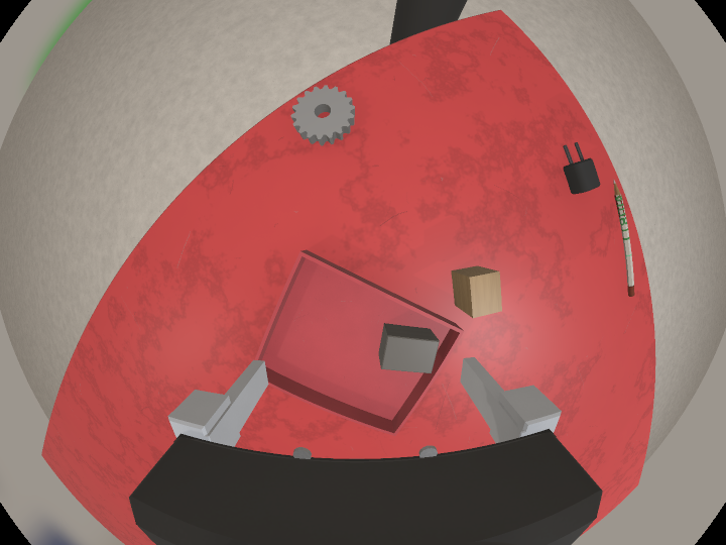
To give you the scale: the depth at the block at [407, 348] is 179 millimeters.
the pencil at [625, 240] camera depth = 198 millimeters
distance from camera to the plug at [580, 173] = 172 millimeters
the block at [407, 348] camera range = 179 millimeters
